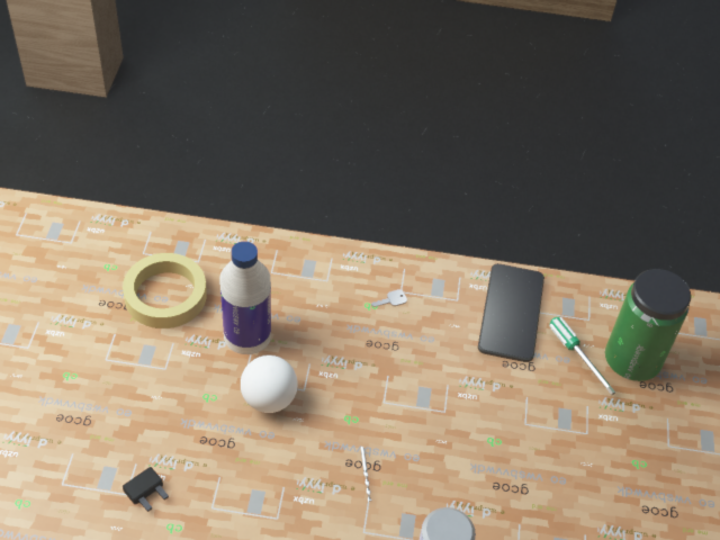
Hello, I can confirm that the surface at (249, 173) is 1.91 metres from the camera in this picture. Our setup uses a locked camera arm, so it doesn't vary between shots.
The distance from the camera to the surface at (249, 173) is 1.91 metres.
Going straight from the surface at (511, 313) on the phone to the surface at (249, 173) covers 0.91 metres.
